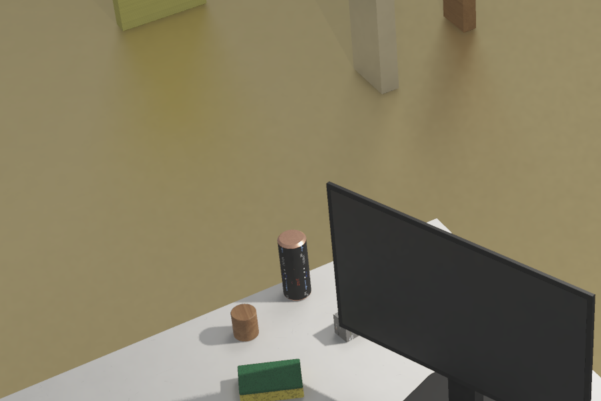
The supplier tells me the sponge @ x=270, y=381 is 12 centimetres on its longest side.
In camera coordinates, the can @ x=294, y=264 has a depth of 340 centimetres.
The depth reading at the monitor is 301 centimetres.
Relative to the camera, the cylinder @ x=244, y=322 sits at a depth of 334 centimetres.
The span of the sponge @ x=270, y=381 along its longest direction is 12 centimetres.
